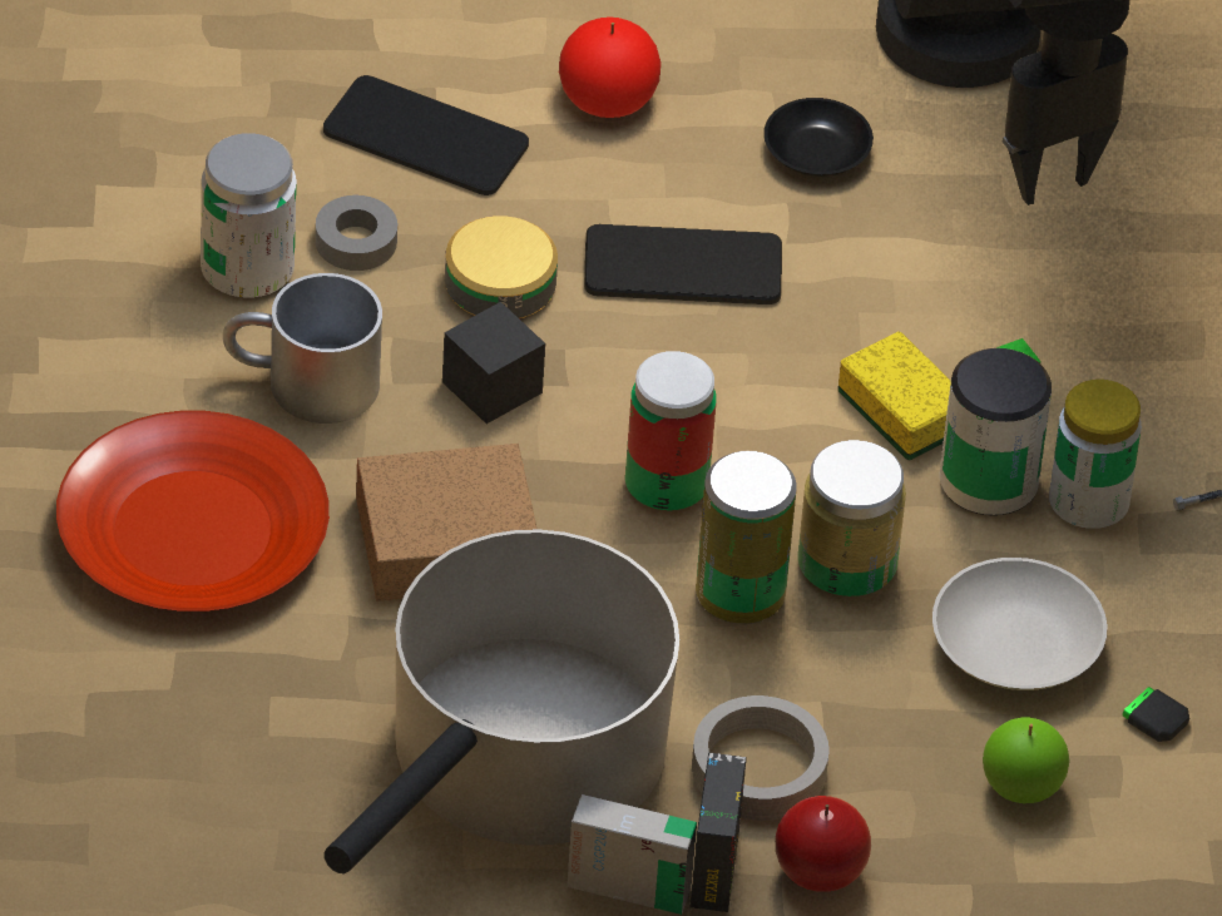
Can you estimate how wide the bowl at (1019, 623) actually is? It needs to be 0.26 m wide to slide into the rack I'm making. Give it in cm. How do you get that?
Depth ≈ 504.8 cm
Opposite edges: (933, 624), (1106, 624)
Span in the image = 1106 - 933 = 173 px
Focal length ≈ 6950 px
True span = depth × span in the image / focal length = 504.8 × 173 / 6950 = 12.6 cm
